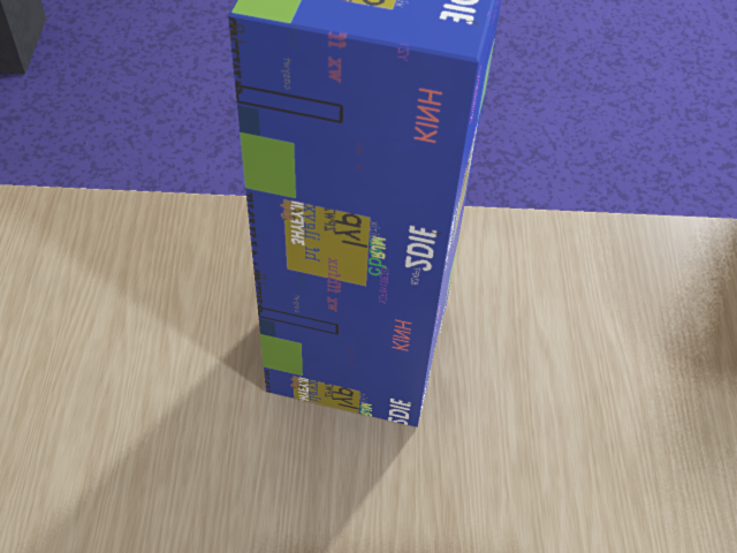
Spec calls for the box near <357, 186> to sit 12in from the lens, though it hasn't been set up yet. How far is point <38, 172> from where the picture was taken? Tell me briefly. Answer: The depth at point <38, 172> is 57in.
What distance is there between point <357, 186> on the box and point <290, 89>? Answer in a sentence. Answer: The segment joining point <357, 186> on the box and point <290, 89> has a length of 1.6in.
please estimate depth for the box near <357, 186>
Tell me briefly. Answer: The box near <357, 186> is at a depth of 11.3in.
